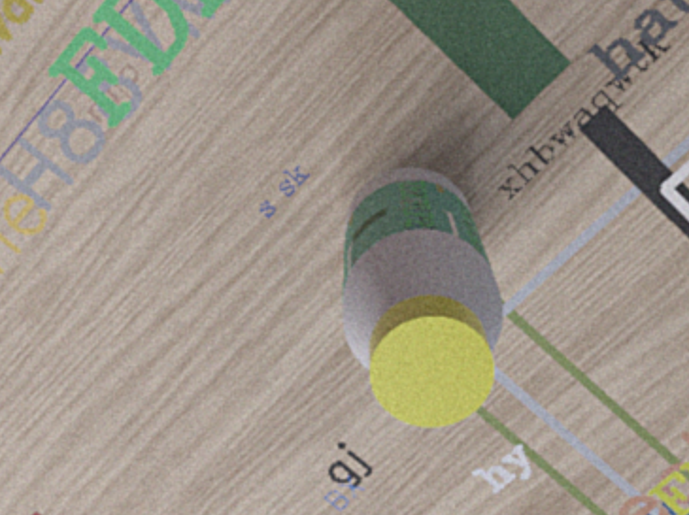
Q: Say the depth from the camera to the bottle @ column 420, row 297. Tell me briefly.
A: Depth: 23.7 cm.
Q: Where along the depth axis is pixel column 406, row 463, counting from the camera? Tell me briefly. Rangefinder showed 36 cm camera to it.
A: 36 cm, as you mentioned.
